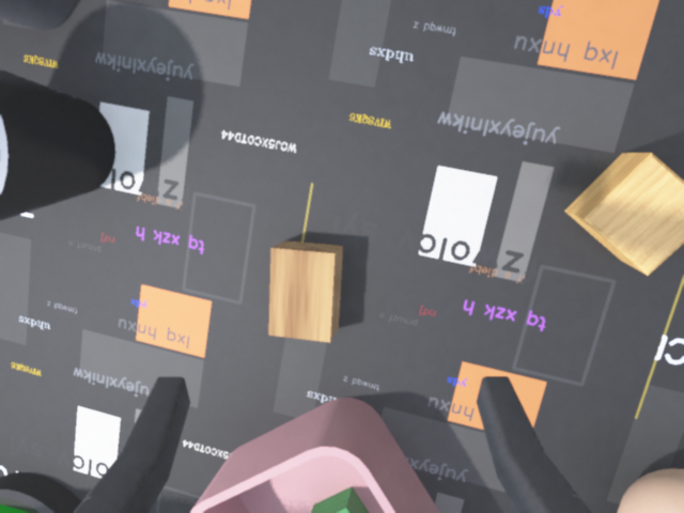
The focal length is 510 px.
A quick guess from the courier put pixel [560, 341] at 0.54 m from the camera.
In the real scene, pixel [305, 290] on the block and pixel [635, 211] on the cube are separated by 0.141 m, point to point.
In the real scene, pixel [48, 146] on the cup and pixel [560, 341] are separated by 0.243 m, point to point.
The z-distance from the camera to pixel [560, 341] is 0.244 m.
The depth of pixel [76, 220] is 0.279 m.
